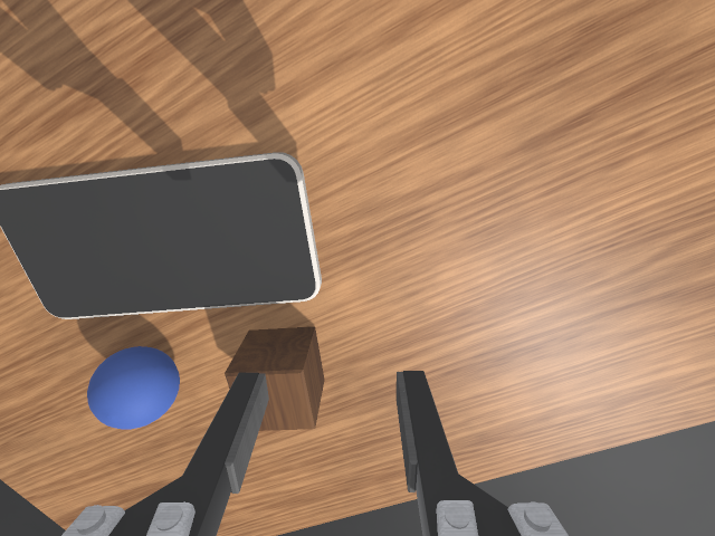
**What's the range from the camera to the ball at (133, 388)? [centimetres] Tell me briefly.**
Maybe 17.9 cm.

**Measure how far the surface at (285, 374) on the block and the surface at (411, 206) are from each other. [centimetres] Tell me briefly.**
Looks like 9.8 cm.

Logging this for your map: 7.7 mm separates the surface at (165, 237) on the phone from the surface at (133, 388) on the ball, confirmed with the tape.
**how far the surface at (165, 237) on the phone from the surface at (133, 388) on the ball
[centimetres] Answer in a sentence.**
Roughly 7.7 cm. The 7.7 mm figure must have the wrong number or unit.

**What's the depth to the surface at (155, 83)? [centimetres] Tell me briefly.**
Depth: 15.3 cm.

